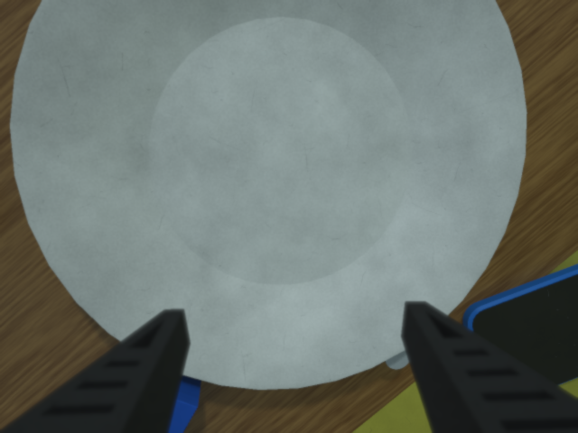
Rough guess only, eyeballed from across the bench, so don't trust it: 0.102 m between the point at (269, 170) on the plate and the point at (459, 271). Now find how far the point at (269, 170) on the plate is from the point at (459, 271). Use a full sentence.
In the real scene, the point at (269, 170) on the plate and the point at (459, 271) are separated by 0.114 m, point to point.
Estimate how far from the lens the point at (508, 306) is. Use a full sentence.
The point at (508, 306) has a depth from the camera of 0.225 m.
